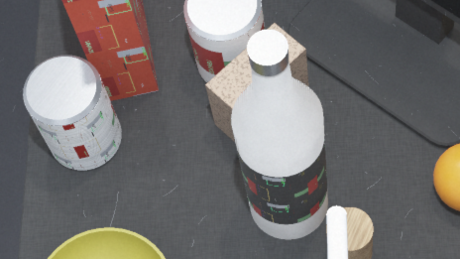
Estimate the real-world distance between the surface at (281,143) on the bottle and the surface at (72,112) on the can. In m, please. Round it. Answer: Approximately 0.23 m.
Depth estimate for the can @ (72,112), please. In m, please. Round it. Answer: I'd say 1.05 m.
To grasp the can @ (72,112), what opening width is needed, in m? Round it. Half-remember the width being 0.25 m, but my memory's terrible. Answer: I'd put it at 0.07 m.
